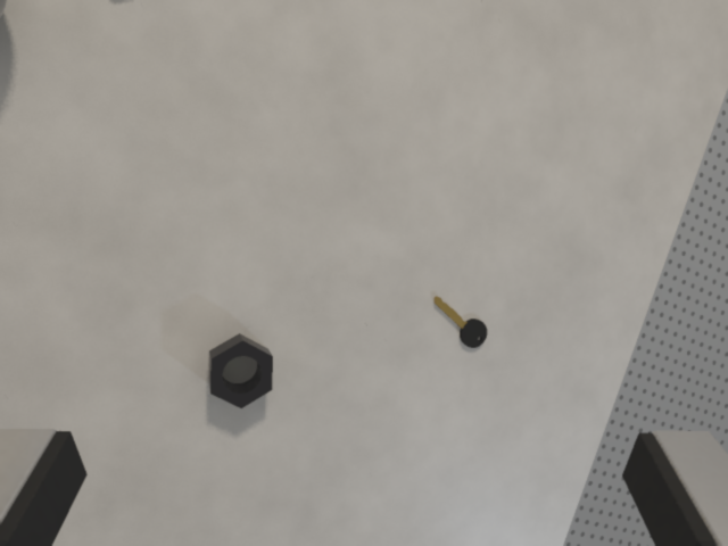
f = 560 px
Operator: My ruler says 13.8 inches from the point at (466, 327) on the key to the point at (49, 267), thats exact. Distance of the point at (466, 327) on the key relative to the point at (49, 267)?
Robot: I get 13.8 inches.
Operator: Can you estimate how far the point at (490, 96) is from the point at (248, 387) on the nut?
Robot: I get 13.1 inches.
